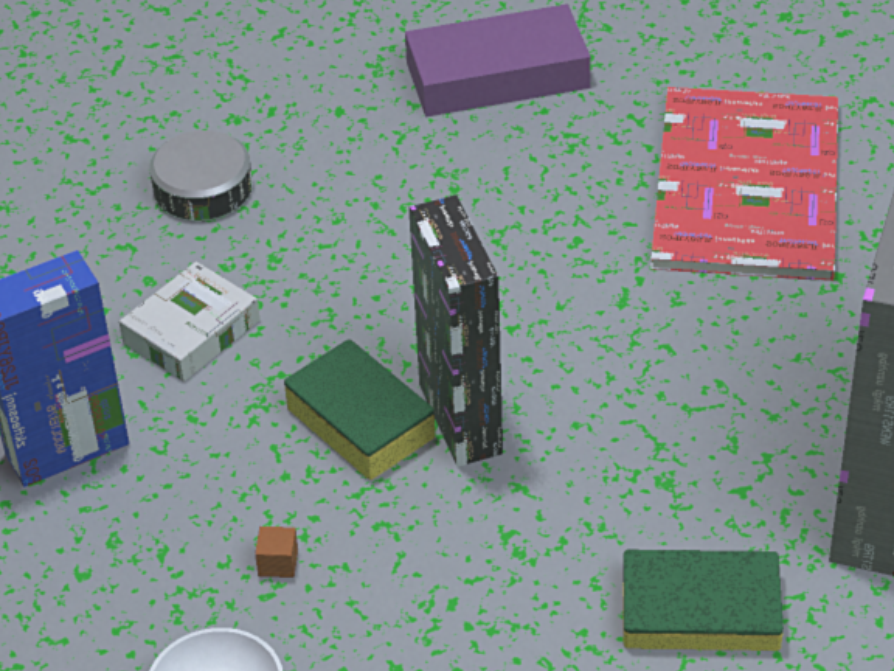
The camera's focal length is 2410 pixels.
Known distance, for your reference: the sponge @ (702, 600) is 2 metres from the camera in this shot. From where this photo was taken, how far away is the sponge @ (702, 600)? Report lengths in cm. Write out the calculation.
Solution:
Depth = 200.0 cm (given)
Answer: 200.0 cm
